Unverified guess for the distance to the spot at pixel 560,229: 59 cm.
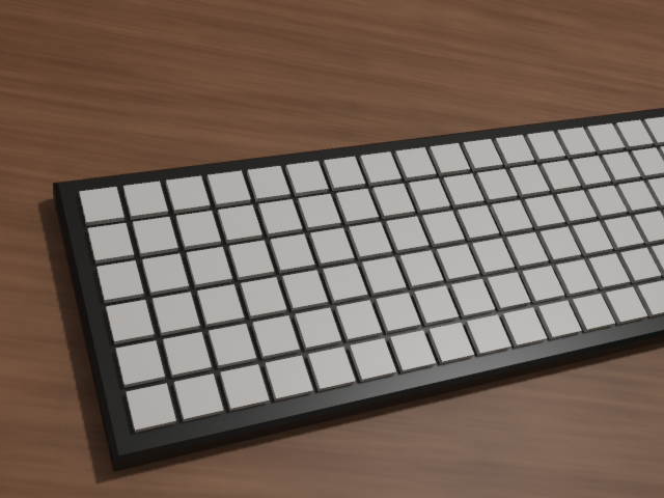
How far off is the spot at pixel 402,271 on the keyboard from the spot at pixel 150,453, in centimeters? My estimate is 14 cm.
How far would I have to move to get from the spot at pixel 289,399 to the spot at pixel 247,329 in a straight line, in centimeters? About 3 cm.
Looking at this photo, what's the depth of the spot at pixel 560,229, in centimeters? Depth: 47 cm.
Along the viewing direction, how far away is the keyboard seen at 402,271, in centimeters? The depth is 43 cm.
